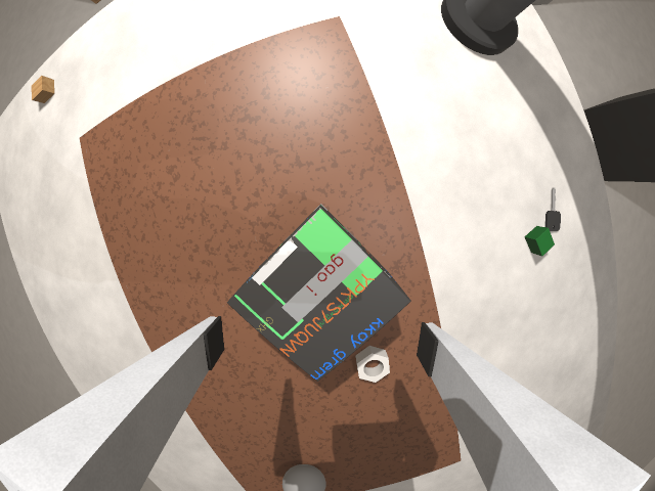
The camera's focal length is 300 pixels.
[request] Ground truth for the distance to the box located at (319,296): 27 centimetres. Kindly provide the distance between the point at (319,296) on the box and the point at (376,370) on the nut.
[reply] about 20 centimetres
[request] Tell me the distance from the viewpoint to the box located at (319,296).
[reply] 27 centimetres
